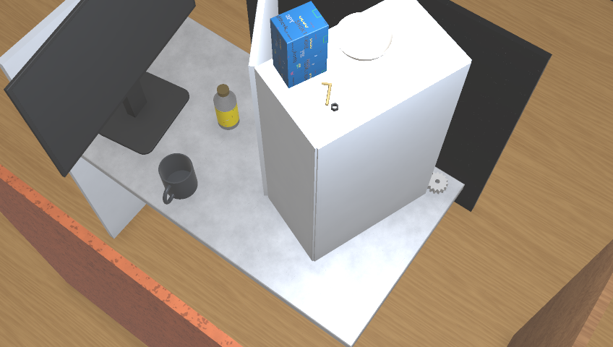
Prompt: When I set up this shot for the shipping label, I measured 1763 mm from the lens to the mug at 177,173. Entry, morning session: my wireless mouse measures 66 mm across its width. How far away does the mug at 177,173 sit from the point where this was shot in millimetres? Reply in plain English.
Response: I'll go with the given 1763 mm.

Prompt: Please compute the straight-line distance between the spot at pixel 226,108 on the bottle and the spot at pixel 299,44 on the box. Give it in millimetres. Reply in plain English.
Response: Straight line: 625 mm.

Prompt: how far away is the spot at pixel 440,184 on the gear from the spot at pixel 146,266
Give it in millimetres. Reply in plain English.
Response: Straight line: 1152 mm.

